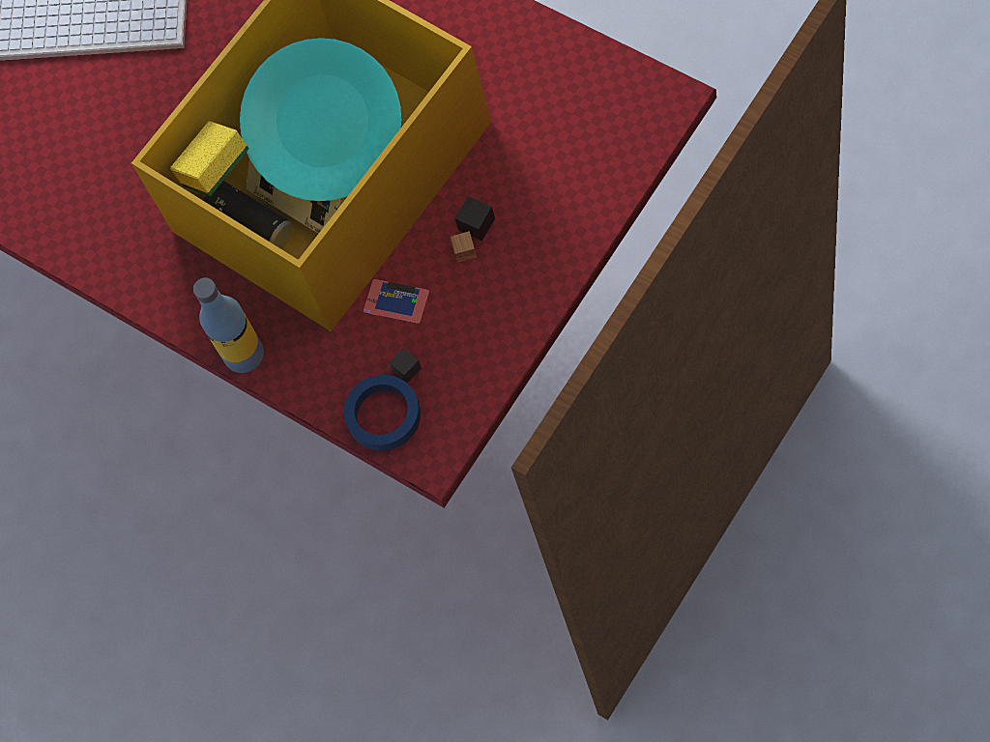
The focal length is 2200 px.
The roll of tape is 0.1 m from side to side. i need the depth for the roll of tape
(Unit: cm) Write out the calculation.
True span = 10.0 cm (your figure)
Opposite edges: (349, 428), (415, 395)
Apparent span = sqrt((415 - 349)^2 + (428 - 395)^2) = 74 px
Distance = focal length * true span / apparent span = 2200 * 10.0 / 74 = 297.3 cm
